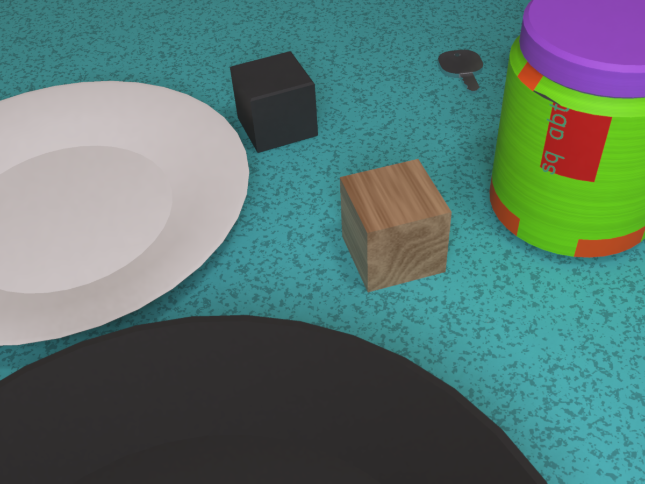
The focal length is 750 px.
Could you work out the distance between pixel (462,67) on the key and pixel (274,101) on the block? about 5.3 inches
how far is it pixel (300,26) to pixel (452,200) about 8 inches
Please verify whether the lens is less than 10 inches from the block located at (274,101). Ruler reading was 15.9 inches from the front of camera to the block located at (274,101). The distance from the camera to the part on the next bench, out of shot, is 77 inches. nope
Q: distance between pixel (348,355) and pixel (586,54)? about 5.8 inches
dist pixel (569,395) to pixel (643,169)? about 3.9 inches
